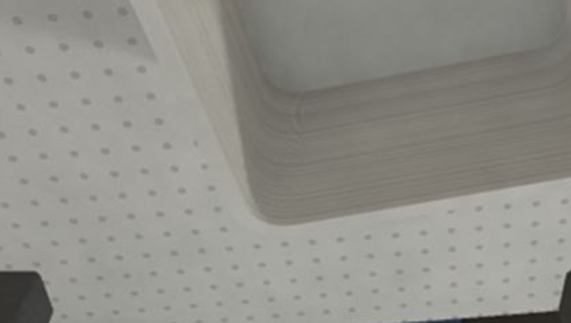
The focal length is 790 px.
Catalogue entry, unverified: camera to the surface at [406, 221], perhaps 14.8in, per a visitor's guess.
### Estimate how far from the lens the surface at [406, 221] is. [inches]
about 15.2in

